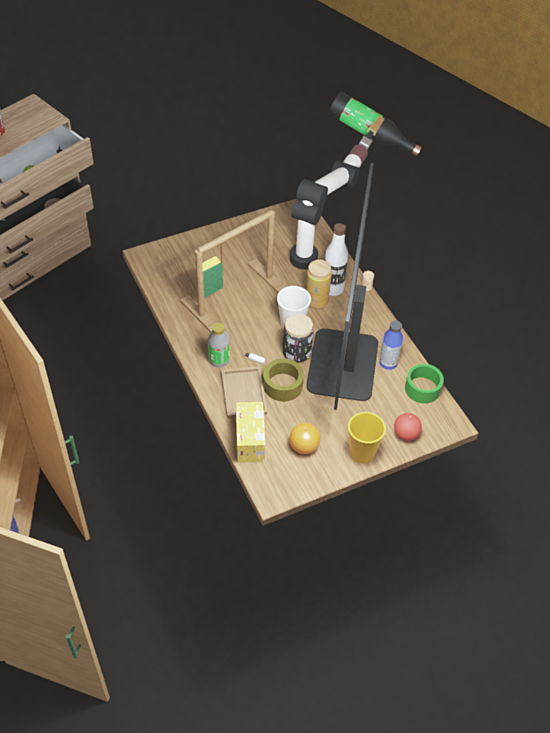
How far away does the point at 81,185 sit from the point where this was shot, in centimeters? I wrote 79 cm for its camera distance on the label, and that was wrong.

Roughly 367 cm.

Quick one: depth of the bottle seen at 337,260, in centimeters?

Roughly 251 cm.

